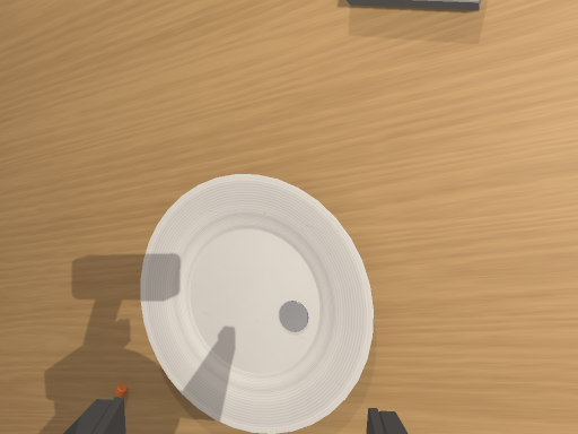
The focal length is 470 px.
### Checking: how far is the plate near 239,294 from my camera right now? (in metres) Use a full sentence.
Measured from the camera, the plate near 239,294 is 0.415 m away.

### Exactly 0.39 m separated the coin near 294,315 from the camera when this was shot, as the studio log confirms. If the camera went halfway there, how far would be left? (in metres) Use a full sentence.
That comes to 0.195 m.

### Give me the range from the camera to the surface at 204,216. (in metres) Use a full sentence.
Measured from the camera, the surface at 204,216 is 0.412 m away.

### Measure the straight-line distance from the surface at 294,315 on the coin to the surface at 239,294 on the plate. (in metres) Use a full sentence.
The segment joining the surface at 294,315 on the coin and the surface at 239,294 on the plate has a length of 0.053 m.

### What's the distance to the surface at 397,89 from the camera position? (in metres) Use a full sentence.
The distance from the camera to the surface at 397,89 is 0.352 m.

